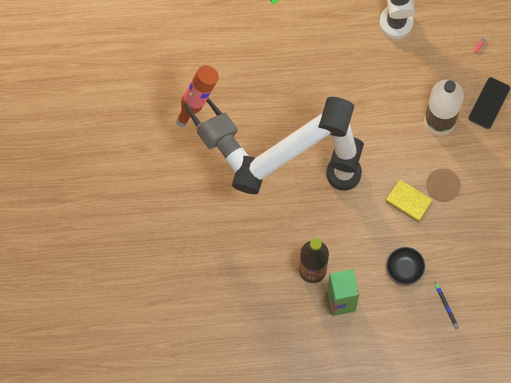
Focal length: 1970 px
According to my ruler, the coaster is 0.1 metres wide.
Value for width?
0.1 metres
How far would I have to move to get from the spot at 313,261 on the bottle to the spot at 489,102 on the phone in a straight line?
0.8 metres
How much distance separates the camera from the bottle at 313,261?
5.6 metres
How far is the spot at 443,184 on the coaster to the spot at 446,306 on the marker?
0.4 metres
